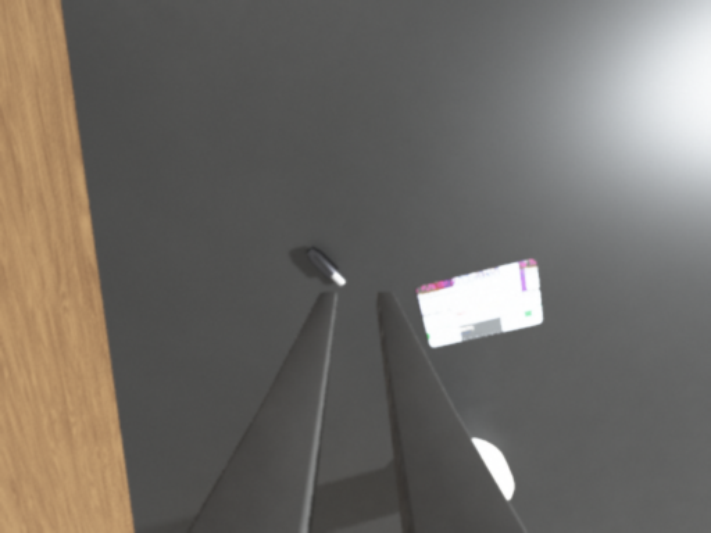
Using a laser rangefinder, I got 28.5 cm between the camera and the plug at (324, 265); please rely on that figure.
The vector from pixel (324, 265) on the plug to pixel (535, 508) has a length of 39.5 cm.
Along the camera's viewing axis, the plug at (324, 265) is 28.5 cm out.
